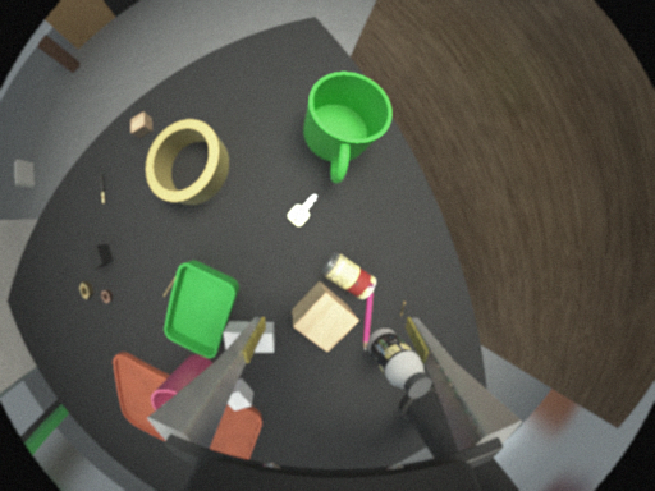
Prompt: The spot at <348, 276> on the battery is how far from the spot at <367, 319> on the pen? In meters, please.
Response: Roughly 0.082 m

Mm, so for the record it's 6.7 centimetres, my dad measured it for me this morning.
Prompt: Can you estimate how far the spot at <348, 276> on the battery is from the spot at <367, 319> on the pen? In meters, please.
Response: 0.067 m

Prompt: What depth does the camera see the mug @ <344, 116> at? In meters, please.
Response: Roughly 0.222 m

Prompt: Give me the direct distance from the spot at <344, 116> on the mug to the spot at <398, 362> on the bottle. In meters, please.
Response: Roughly 0.262 m

